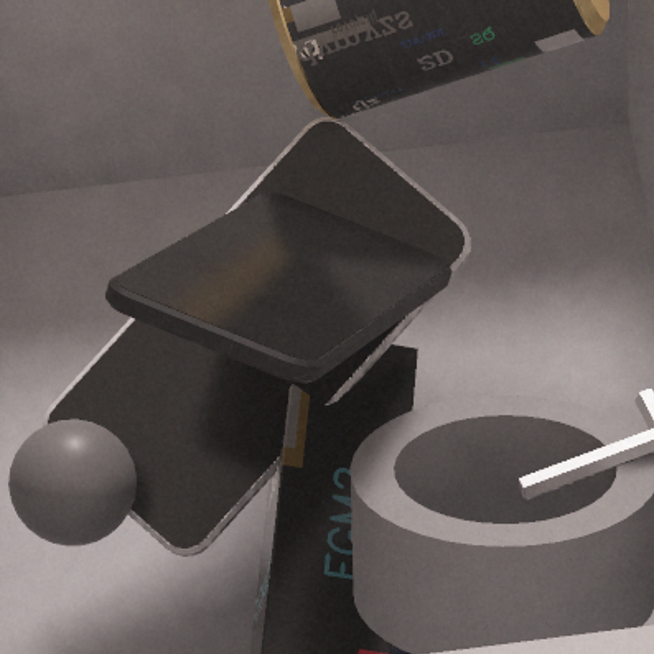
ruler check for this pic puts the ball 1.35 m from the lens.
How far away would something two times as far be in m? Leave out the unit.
2.7

